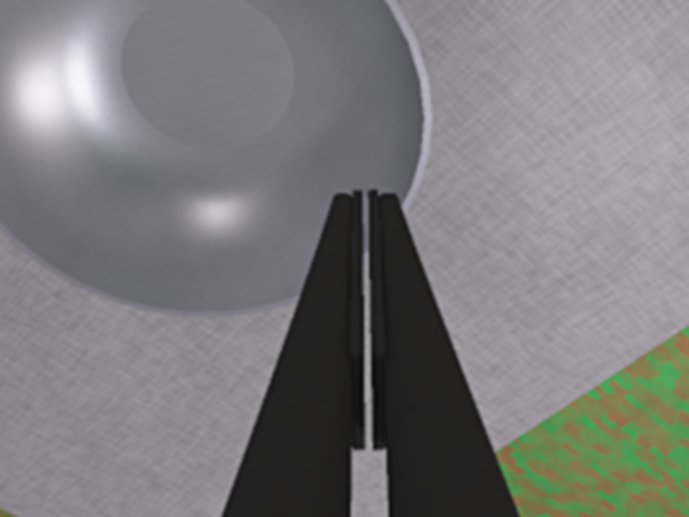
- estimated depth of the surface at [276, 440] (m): 0.07
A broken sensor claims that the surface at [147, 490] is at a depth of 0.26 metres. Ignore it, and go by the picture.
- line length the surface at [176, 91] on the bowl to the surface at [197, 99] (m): 0.01
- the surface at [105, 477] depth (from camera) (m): 0.51
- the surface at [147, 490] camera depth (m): 0.52
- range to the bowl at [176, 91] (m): 0.35
